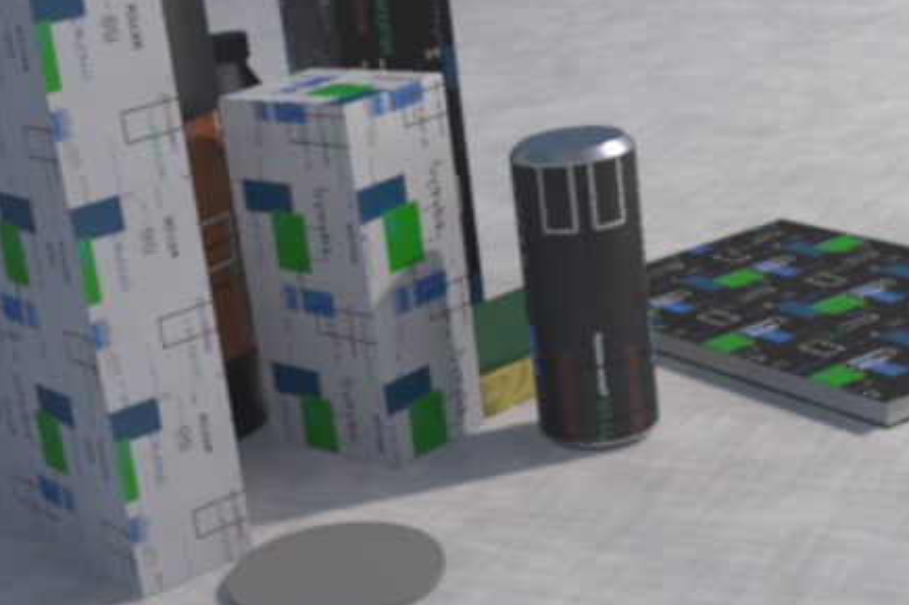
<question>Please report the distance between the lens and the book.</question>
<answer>87.5 centimeters</answer>
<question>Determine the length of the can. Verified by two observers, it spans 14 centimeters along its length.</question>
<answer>14 centimeters</answer>
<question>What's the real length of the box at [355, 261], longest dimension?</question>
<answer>17.9 centimeters</answer>
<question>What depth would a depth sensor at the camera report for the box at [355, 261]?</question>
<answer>81 centimeters</answer>
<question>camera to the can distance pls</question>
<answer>79.4 centimeters</answer>
